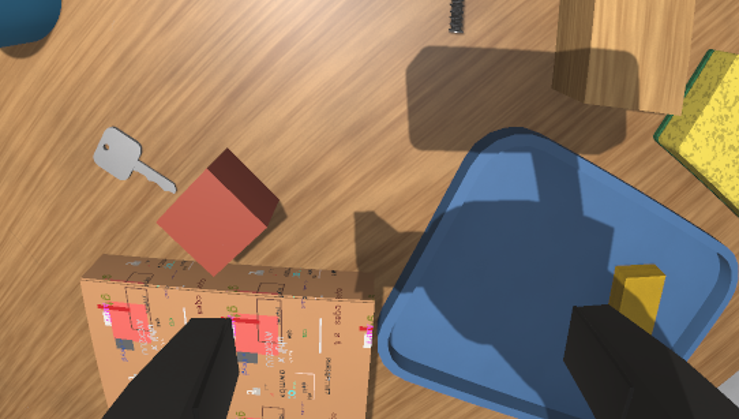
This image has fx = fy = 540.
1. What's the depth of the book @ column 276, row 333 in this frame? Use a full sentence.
The book @ column 276, row 333 is at a depth of 11.5 inches.
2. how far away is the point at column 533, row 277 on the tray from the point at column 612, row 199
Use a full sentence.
A string stretched from the point at column 533, row 277 on the tray to the point at column 612, row 199 would measure 2.6 inches.
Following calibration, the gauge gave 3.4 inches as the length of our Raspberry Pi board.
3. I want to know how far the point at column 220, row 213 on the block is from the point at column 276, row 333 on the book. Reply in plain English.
Straight-line distance, the point at column 220, row 213 on the block to the point at column 276, row 333 on the book: 3.1 inches.
